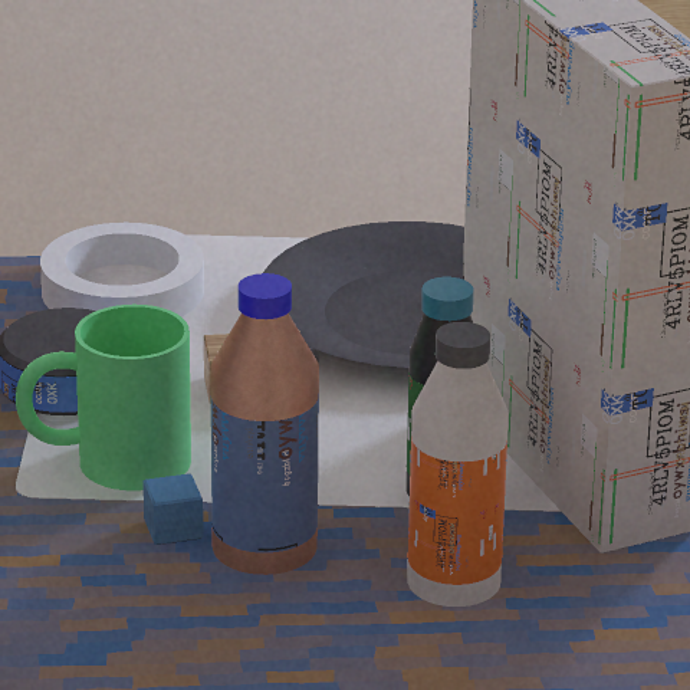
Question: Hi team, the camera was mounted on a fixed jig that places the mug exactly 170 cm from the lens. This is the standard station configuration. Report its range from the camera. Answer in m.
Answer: 1.7 meters

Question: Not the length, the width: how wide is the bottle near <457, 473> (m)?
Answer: 0.05 meters

